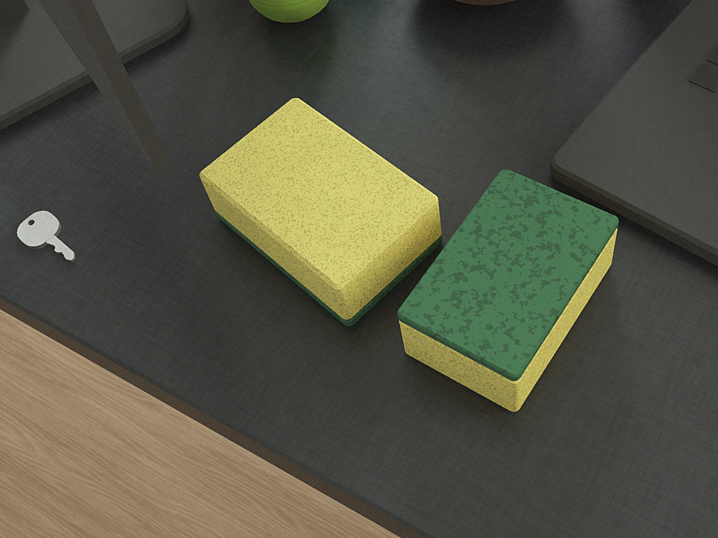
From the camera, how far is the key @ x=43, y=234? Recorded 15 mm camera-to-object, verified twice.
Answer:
About 531 mm, going by the photo. Is 15 mm a typo?
